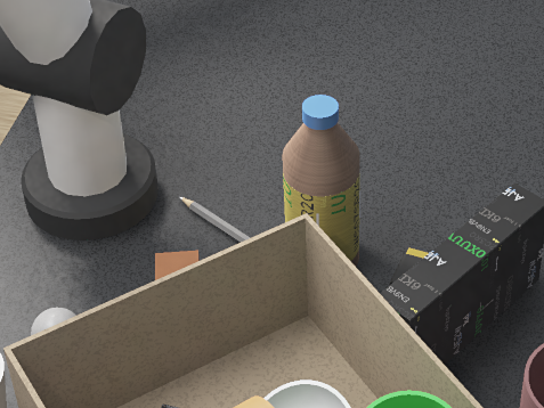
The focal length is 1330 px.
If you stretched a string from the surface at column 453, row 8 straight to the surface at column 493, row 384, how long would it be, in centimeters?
54
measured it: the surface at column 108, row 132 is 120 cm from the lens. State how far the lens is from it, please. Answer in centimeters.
120
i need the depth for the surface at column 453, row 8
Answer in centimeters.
149
